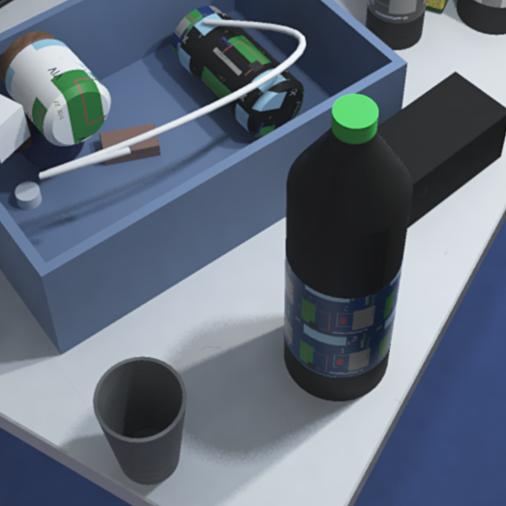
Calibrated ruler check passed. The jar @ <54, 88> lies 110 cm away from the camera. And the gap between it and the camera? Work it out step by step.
Distance ≈ 110.0 cm, as given
Answer: 110.0 cm
